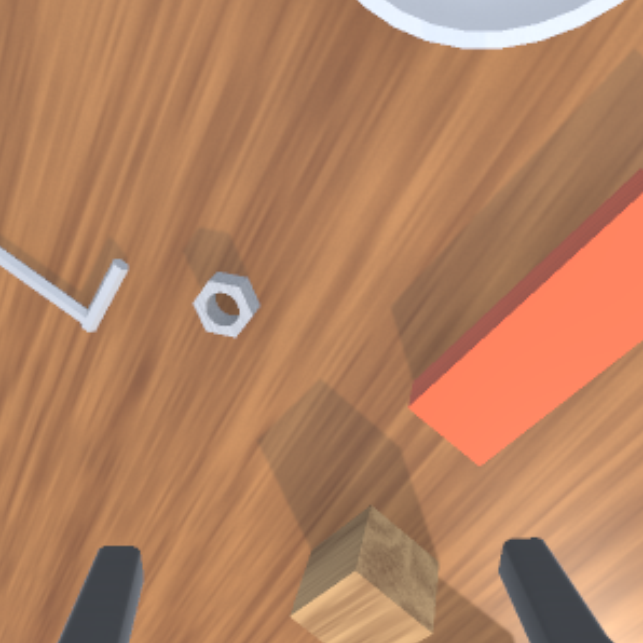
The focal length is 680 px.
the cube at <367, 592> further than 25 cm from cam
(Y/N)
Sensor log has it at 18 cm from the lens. N
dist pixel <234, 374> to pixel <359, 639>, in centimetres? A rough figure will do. 9 cm
